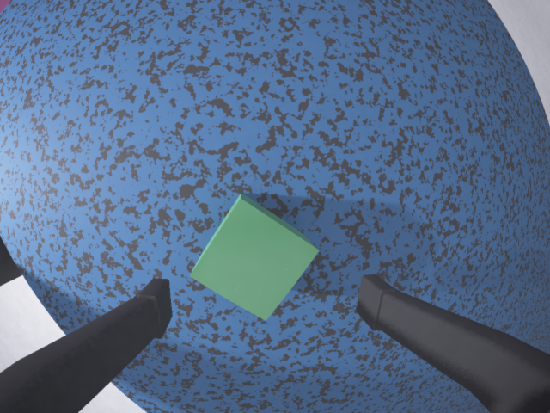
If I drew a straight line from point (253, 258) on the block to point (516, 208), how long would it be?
407 mm or so.

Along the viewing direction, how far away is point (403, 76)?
224 mm from the camera.

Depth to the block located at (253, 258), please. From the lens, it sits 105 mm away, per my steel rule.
It's 105 mm away.

